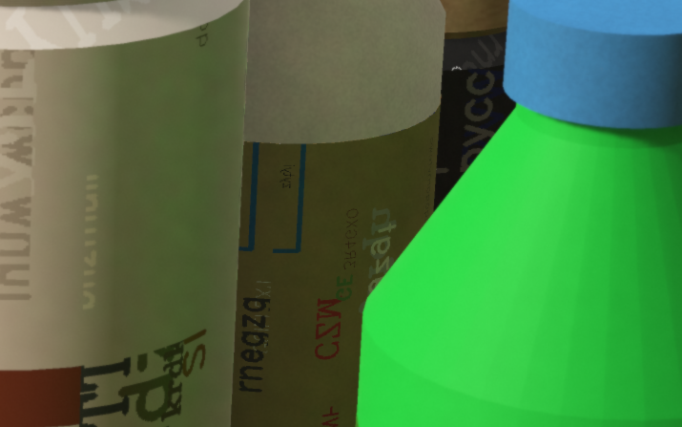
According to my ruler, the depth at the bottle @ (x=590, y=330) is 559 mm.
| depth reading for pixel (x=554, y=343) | 559 mm |
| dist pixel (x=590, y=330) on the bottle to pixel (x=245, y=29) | 133 mm |
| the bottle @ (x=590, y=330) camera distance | 559 mm |
